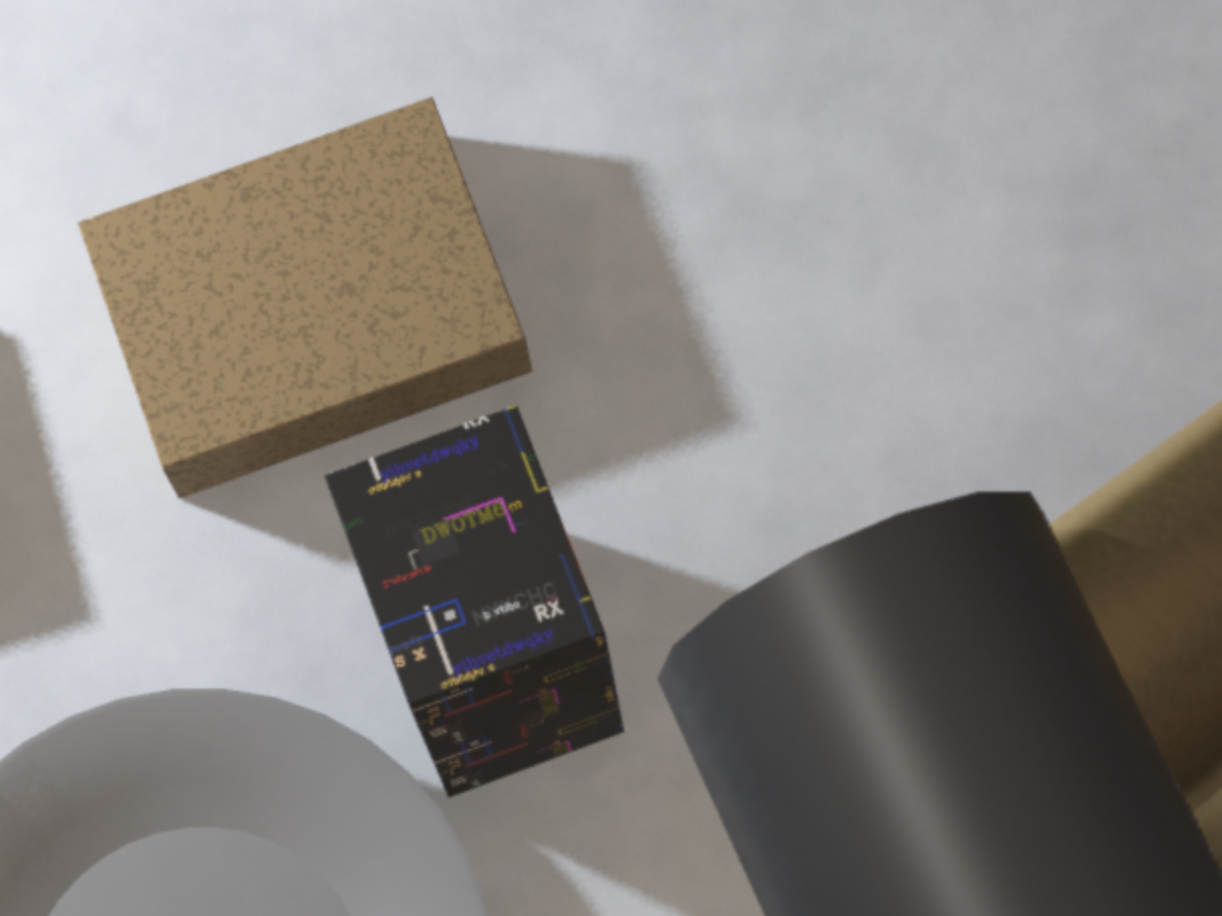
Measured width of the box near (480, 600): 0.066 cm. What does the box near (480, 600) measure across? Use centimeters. 0.066 cm can't be right. It looks like about 6.5 cm.
